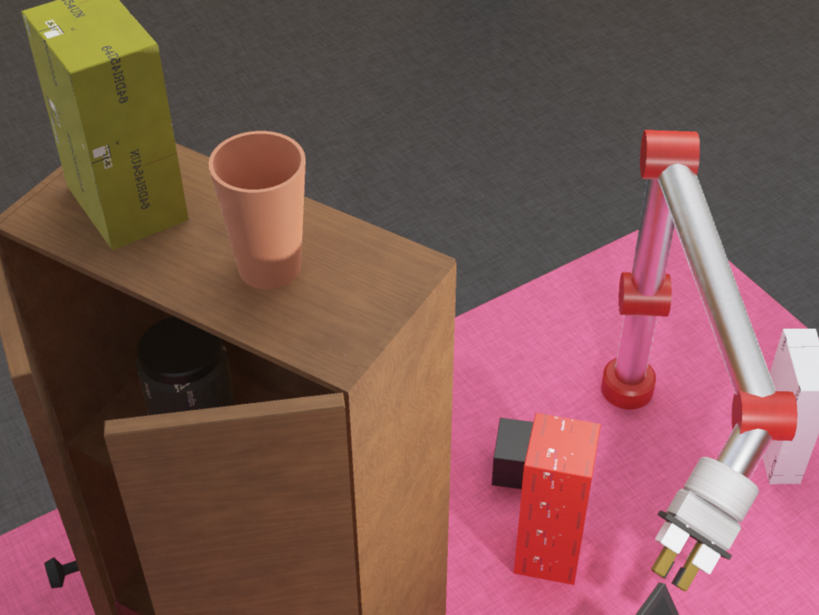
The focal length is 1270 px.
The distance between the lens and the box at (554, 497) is 4.4 ft.
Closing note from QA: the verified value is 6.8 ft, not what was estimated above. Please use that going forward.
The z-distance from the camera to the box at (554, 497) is 6.8 ft.
